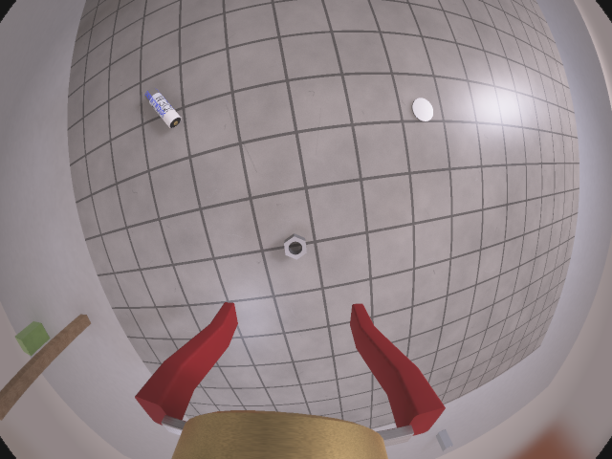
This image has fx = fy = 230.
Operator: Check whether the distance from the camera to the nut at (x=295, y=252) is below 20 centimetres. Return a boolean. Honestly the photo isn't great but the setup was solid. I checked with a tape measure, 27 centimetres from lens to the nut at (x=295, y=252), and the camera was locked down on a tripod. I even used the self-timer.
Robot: false
